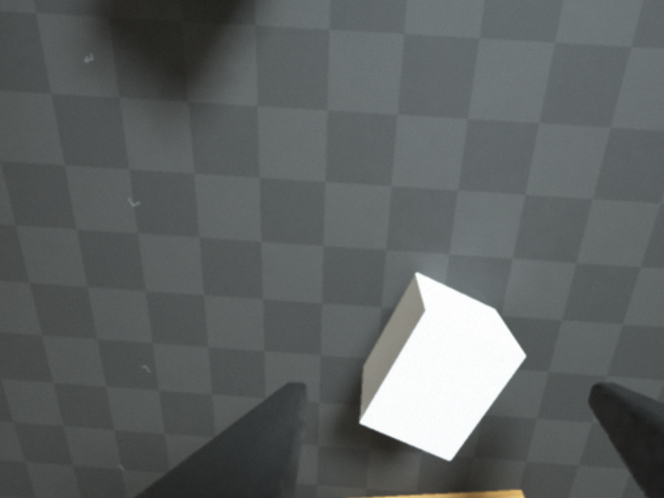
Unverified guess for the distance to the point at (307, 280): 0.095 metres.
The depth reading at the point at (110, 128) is 0.14 metres.
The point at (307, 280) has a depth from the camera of 0.147 metres.
